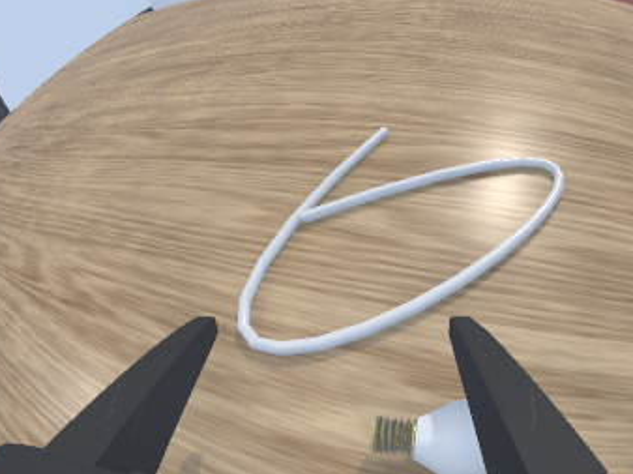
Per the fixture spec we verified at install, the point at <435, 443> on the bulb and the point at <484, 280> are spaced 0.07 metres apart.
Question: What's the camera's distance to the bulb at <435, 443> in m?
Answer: 0.082 metres

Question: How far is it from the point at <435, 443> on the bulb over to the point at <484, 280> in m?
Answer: 0.07 metres

